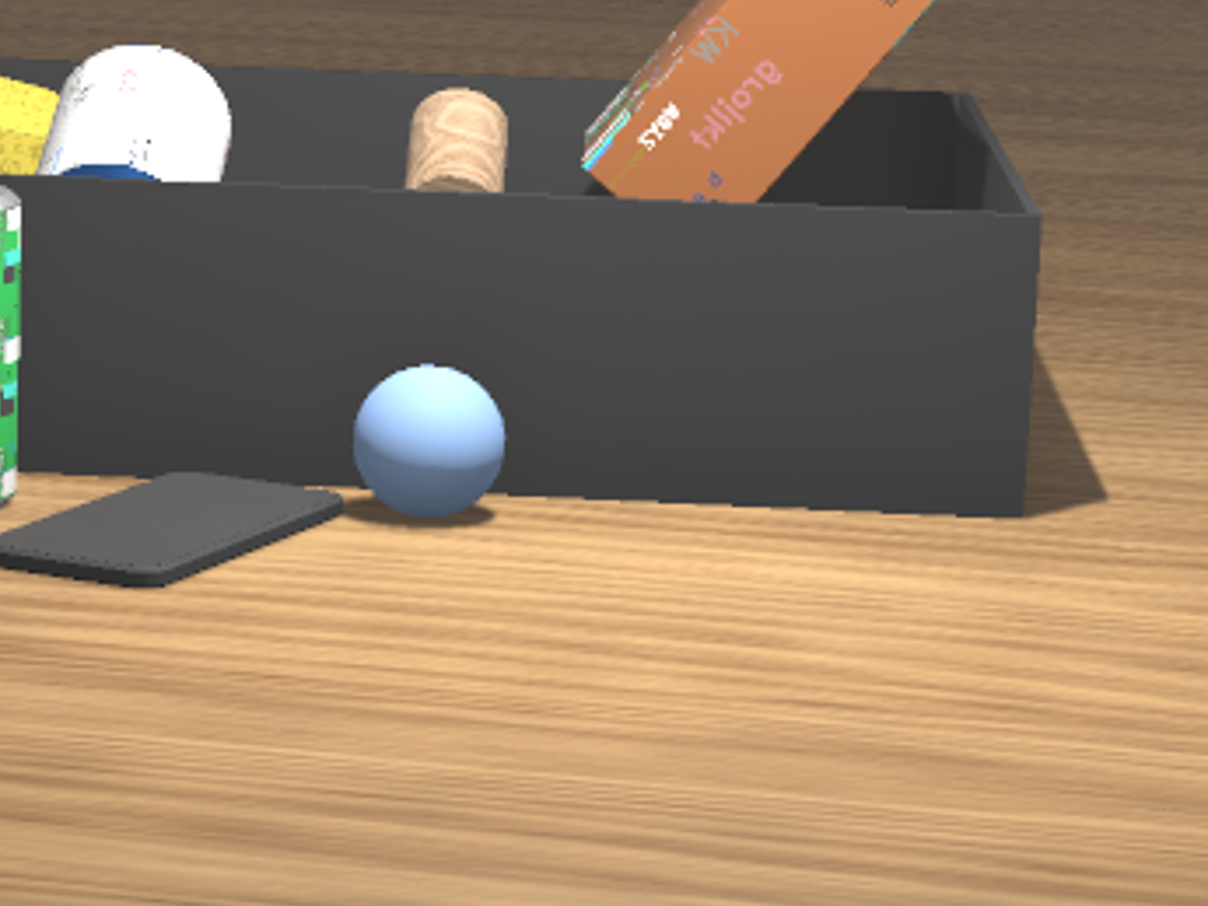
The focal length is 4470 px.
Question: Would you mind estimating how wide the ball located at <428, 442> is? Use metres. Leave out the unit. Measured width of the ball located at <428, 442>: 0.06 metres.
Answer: 0.06

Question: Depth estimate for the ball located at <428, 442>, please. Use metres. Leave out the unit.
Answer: 1.82

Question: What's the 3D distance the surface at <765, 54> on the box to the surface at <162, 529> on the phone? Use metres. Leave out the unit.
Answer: 0.41

